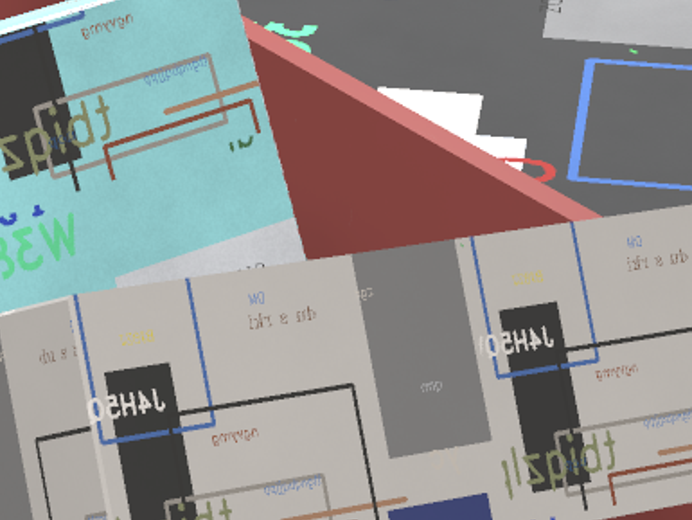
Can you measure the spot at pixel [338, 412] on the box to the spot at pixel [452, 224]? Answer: Approx. 0.227 meters.
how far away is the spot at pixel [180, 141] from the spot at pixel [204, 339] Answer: Approx. 0.195 meters.
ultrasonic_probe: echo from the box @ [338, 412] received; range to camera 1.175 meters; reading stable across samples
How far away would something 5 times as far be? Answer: 5.875 meters.
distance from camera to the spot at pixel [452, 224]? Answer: Approx. 1.396 meters.
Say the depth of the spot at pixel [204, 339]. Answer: Approx. 1.155 meters.
